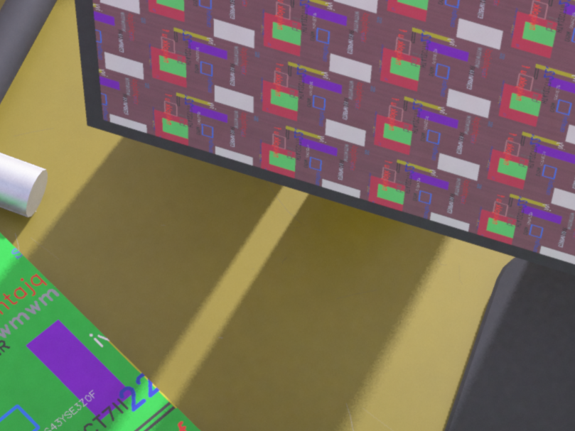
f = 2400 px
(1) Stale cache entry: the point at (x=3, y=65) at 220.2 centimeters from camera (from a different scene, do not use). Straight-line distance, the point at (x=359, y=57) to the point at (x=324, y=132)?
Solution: roughly 6.8 centimeters
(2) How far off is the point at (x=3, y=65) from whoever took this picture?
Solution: roughly 130.1 centimeters
